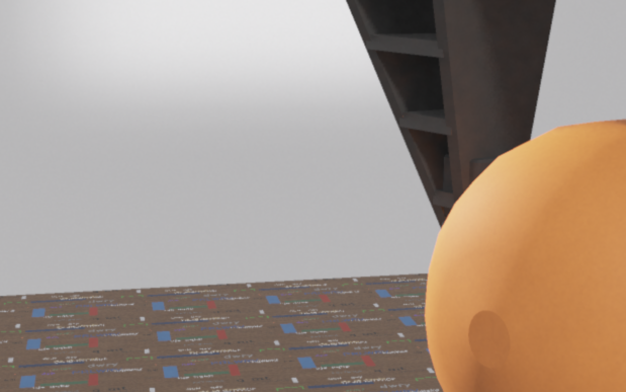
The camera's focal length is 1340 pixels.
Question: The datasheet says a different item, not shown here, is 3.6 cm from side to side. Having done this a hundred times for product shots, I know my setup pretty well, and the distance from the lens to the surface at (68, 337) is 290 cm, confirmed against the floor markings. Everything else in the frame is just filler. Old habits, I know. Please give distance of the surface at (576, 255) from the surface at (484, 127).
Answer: ~3.9 cm

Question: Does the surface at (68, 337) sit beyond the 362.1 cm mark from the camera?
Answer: nope

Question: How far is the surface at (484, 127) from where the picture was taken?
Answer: ~17.5 cm

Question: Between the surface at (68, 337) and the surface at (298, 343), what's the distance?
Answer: ~49.5 cm

